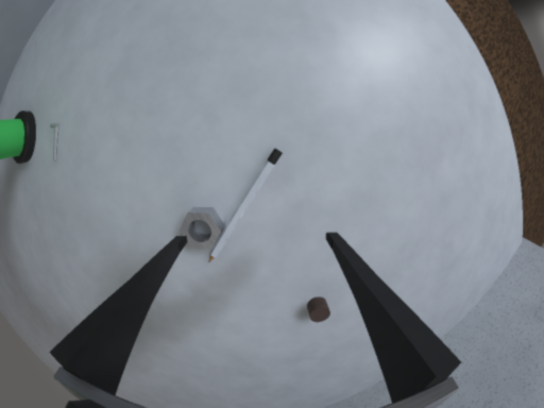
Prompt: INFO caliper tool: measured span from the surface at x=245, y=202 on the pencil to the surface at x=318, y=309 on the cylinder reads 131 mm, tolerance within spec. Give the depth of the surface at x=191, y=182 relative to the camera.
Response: 175 mm

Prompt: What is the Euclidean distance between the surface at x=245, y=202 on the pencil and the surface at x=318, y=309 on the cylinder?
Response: 131 mm

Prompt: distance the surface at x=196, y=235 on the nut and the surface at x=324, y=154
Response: 132 mm

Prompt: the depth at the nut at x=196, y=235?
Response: 179 mm

